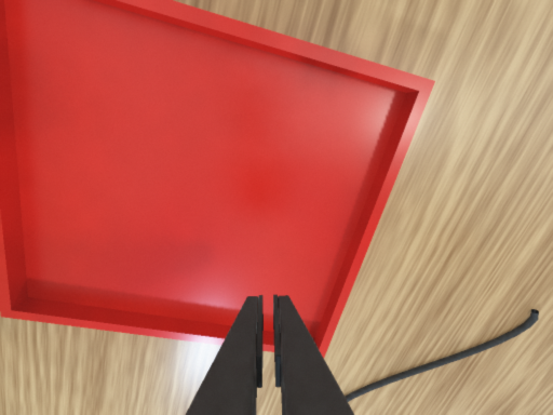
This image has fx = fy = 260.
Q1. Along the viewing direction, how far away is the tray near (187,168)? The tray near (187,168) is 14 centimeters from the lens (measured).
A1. 14 centimeters

